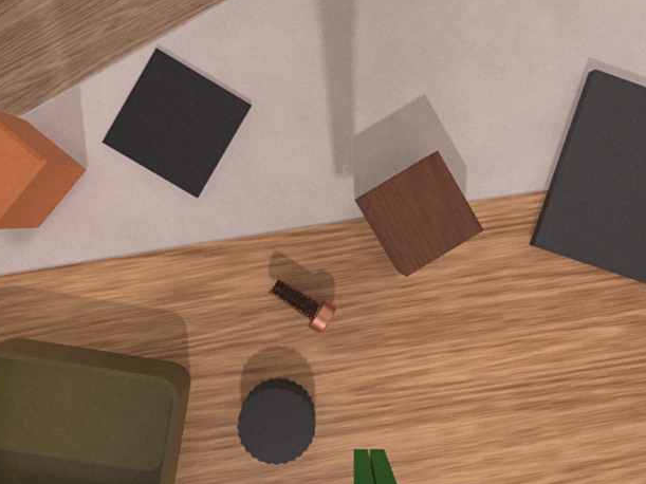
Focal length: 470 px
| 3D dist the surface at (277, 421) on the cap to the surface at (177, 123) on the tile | 14.7 cm |
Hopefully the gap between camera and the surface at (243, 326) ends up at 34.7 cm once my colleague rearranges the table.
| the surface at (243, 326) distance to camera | 22.7 cm |
